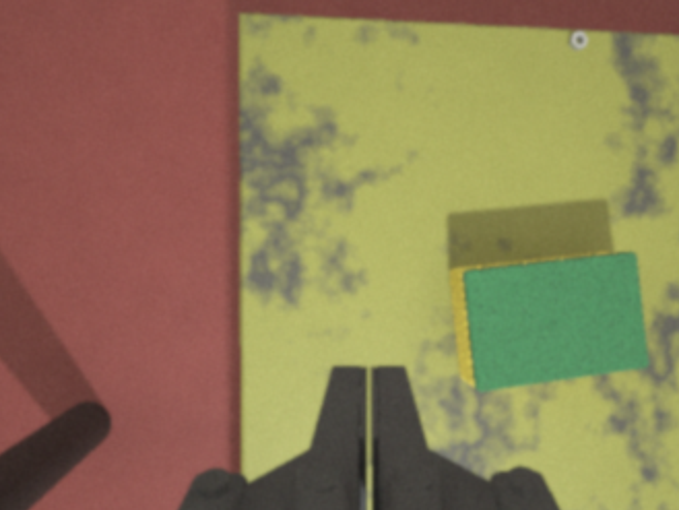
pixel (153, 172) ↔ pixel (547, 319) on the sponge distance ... 0.939 m
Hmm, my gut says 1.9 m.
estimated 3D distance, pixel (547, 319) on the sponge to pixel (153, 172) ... 0.939 m
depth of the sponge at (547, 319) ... 0.292 m
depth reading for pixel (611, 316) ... 0.295 m
